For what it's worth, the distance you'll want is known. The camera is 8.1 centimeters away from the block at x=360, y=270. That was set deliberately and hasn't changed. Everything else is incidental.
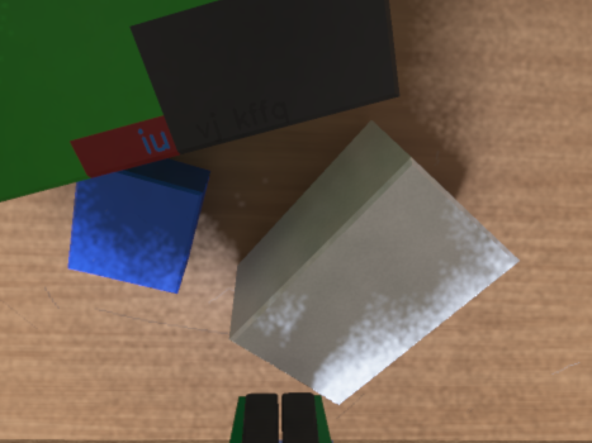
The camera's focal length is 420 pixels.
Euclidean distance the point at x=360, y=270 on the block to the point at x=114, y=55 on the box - 5.6 centimeters
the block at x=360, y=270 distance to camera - 8.1 centimeters
